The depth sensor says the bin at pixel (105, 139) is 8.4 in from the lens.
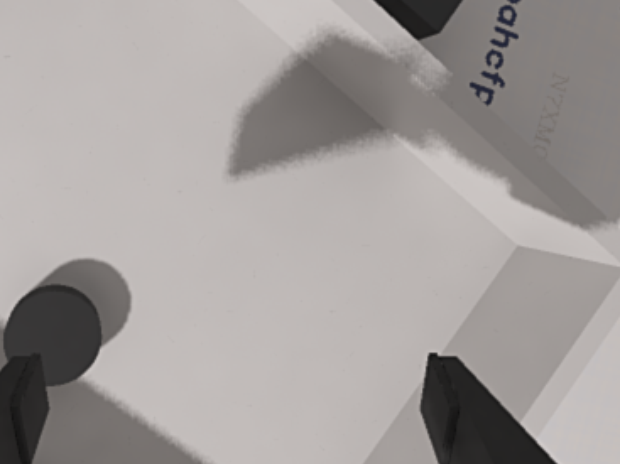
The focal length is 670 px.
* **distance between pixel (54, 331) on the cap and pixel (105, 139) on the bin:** 2.5 in
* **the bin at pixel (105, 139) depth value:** 8.4 in
